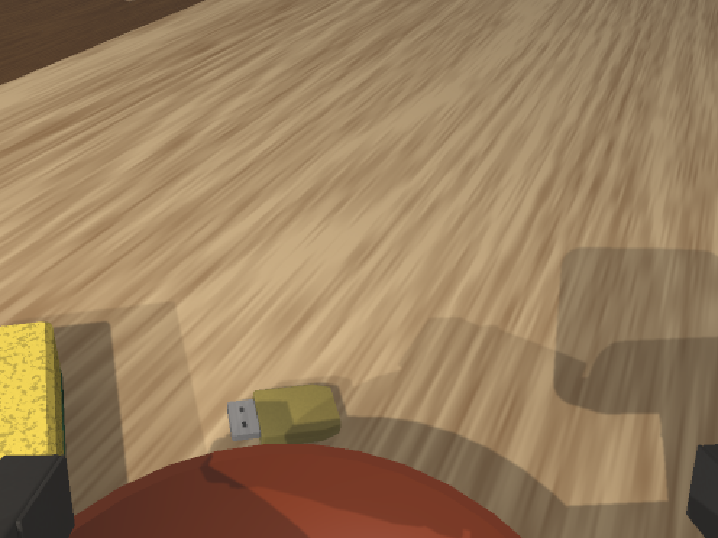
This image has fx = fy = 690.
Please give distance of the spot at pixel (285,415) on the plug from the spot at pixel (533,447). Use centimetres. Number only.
8.7
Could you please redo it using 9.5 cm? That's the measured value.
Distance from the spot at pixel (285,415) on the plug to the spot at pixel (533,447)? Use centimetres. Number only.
9.5
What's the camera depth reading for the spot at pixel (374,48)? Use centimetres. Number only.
54.2
